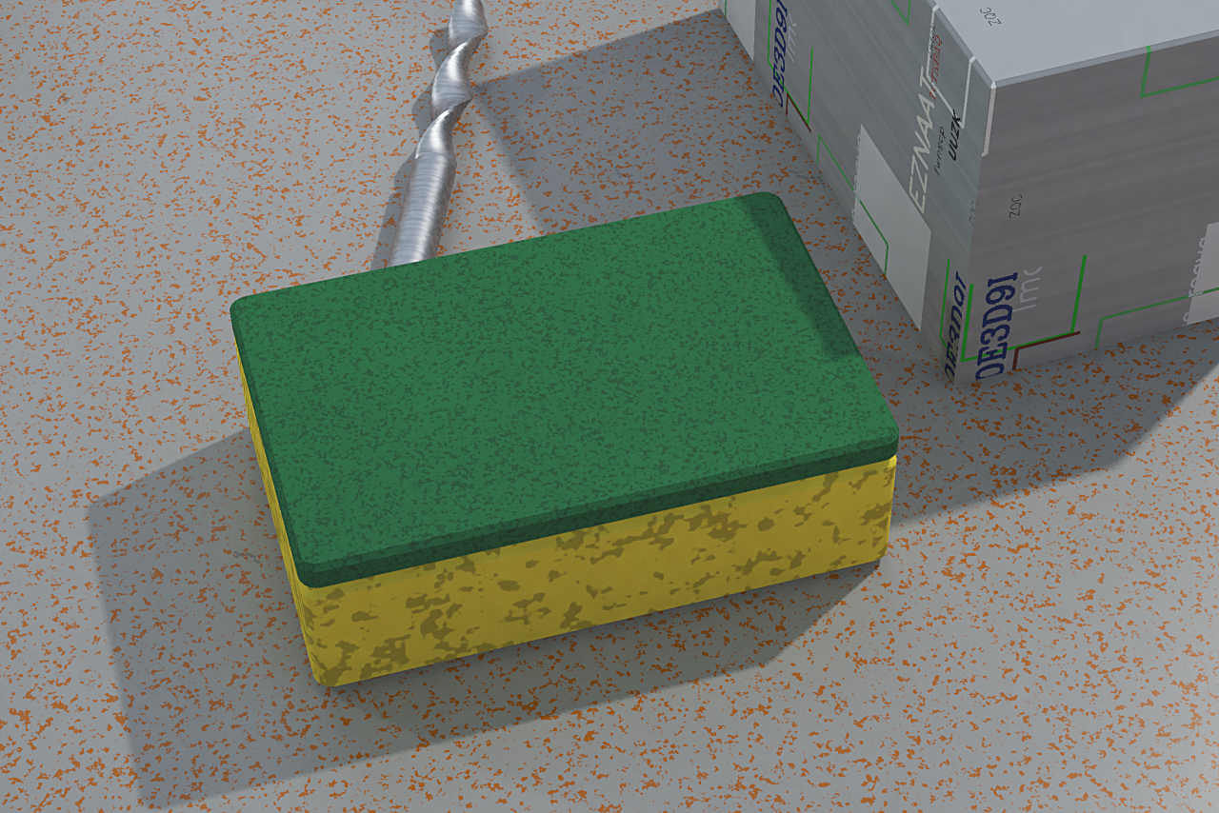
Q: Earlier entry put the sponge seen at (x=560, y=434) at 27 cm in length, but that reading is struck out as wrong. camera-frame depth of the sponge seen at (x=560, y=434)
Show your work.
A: Actual span: about 10.6 cm
Opposite edges: (267, 496), (862, 358)
Apparent span = sqrt((862 - 267)^2 + (496 - 358)^2) = 611 px
Focal length: about 2480 px
Distance = focal length * actual span / apparent span = 2480 * 10.6 / 611 = 43.0 cm
